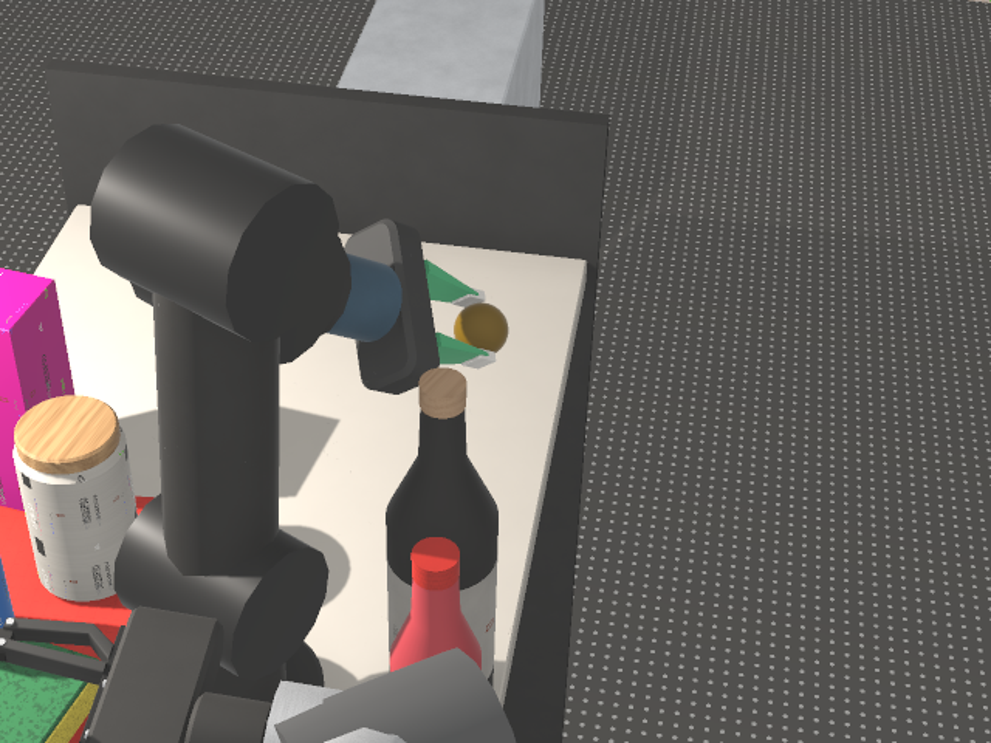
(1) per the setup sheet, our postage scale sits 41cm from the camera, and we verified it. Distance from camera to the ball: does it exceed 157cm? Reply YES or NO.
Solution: NO
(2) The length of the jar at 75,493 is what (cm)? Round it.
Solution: It measures roughly 16cm.
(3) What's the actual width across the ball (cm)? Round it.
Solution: 4cm or so.
